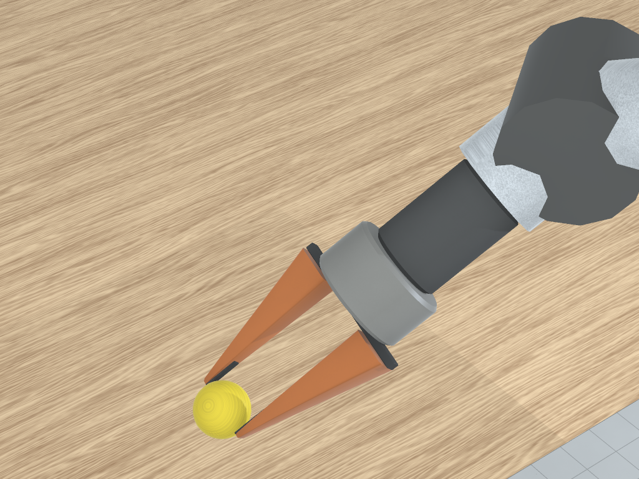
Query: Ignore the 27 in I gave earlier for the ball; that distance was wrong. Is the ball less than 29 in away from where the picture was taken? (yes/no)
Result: No
